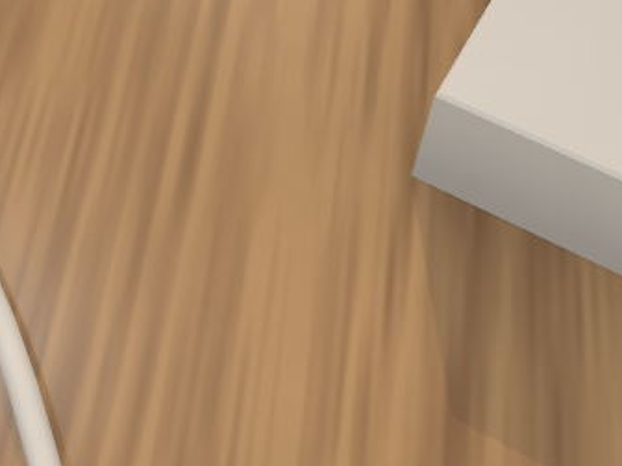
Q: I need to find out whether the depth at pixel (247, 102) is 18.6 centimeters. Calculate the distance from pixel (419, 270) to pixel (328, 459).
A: 5.1 centimeters
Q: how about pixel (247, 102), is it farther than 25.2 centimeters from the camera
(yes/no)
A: No
